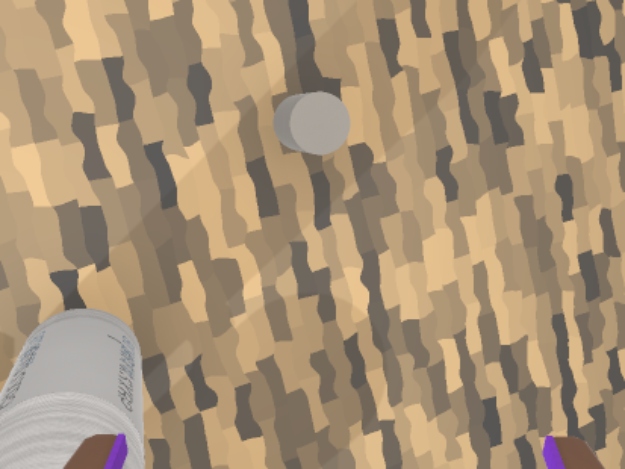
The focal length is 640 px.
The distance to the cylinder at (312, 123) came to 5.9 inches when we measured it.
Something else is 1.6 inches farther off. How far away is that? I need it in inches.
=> 7.5 inches.
